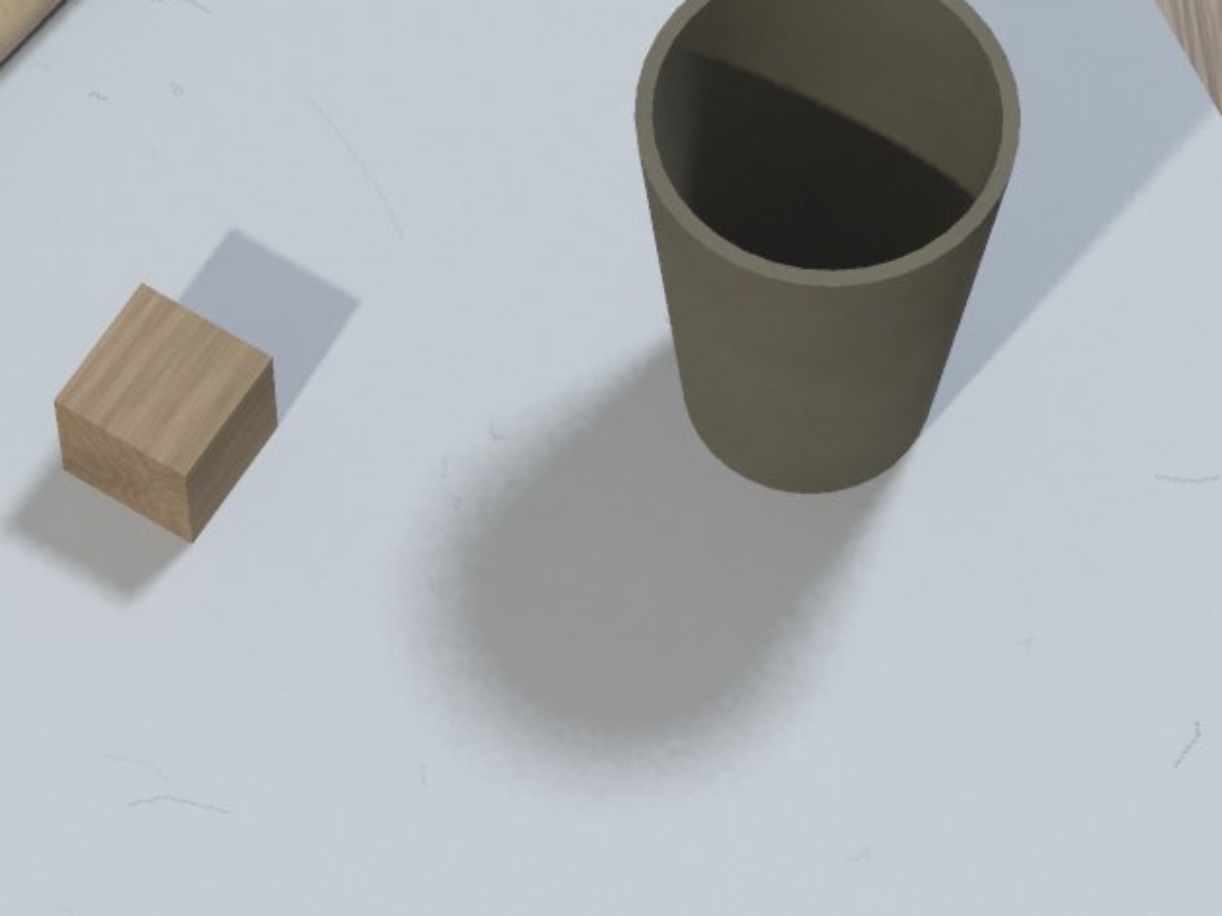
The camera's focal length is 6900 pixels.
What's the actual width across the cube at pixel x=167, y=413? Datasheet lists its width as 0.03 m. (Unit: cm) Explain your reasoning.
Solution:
Physical span = 3.0 cm (given)
No estimate is needed, so the answer is 3.0 cm.
